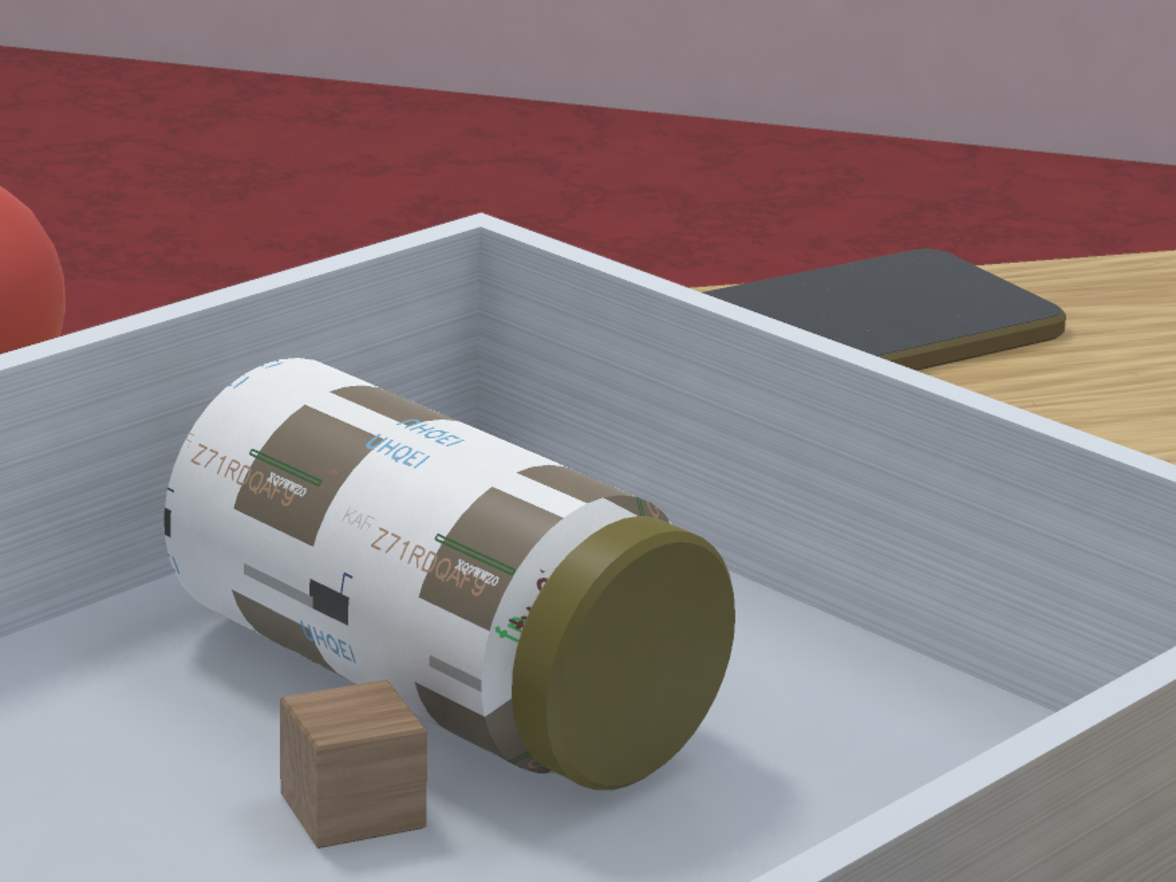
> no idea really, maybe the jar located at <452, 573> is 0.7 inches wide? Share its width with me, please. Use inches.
2.5 inches
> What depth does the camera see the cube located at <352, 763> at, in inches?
26.9 inches
